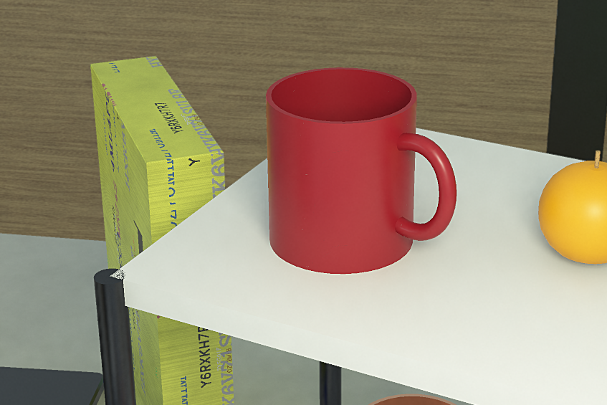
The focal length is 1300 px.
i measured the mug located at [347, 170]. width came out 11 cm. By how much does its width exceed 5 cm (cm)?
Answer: 6 cm
